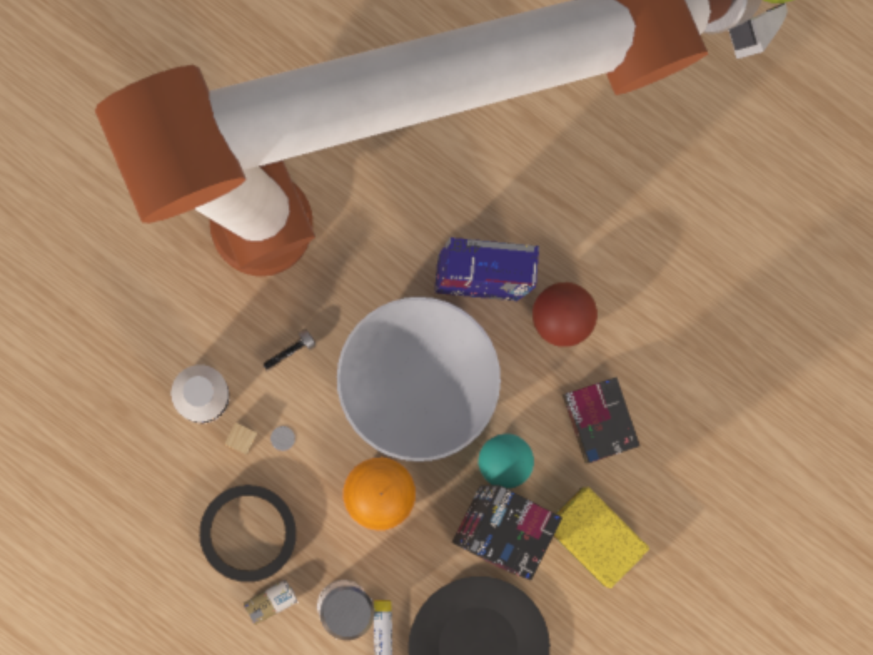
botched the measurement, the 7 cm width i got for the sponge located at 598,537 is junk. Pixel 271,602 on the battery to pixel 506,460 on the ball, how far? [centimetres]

28 cm

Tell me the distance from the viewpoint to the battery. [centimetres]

218 cm

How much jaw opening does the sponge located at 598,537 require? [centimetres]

6 cm

